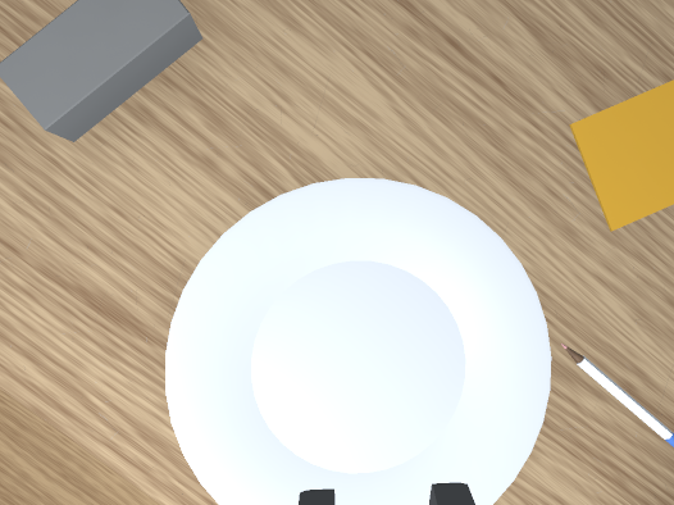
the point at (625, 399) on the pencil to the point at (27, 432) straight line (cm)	112.9
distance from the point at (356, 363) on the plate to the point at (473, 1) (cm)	25.7
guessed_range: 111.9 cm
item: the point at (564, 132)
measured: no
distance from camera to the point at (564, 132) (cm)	40.1
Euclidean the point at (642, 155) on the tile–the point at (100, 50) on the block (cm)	35.8
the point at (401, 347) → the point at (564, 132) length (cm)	18.6
